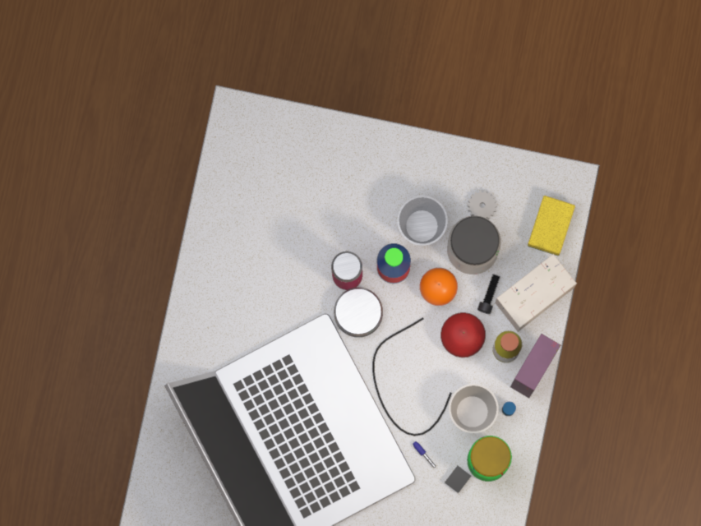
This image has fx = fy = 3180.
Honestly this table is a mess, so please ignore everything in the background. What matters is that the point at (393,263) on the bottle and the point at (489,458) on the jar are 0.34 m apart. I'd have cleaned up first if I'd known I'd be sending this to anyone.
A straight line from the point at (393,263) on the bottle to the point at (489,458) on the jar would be 0.34 m long.
